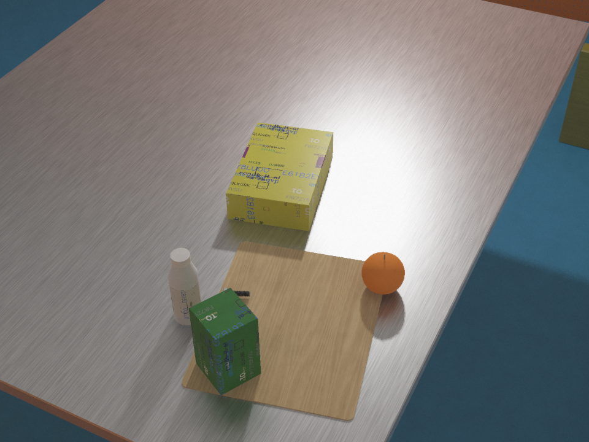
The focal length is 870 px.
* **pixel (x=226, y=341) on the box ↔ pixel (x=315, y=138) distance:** 55.4 cm
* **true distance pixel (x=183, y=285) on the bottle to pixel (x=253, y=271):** 17.7 cm
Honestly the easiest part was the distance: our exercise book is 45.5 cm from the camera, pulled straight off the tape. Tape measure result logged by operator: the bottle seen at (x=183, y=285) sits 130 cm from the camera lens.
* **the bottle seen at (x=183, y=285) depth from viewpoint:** 130 cm
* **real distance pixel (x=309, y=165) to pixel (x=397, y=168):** 18.9 cm
